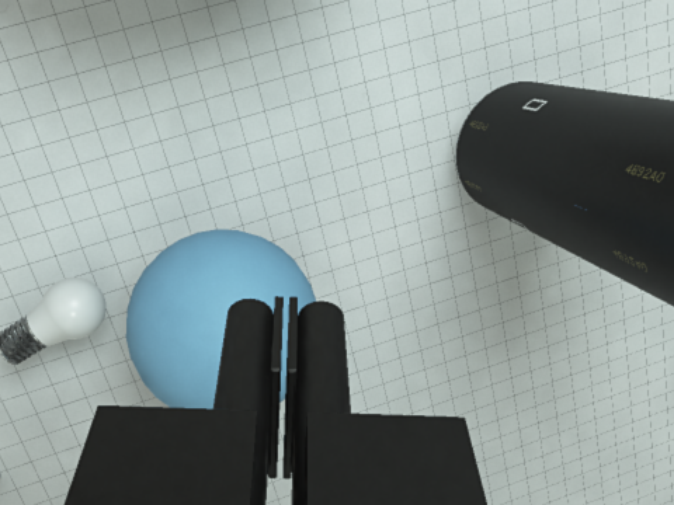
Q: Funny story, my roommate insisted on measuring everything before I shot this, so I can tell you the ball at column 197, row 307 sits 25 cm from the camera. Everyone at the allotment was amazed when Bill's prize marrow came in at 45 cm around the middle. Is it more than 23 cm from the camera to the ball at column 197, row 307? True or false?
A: true
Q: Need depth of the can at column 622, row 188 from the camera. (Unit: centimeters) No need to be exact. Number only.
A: 22
